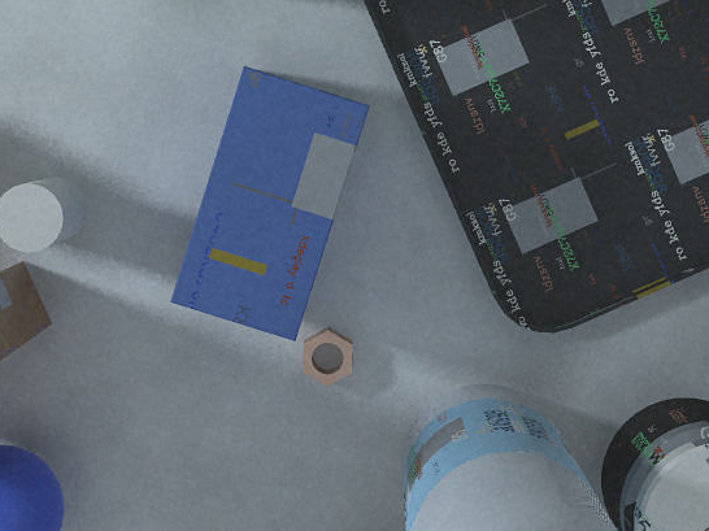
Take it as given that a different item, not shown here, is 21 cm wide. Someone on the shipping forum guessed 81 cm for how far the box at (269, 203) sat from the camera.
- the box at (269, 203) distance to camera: 71.9 cm
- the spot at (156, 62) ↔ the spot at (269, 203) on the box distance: 12 cm
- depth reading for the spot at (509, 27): 78.1 cm
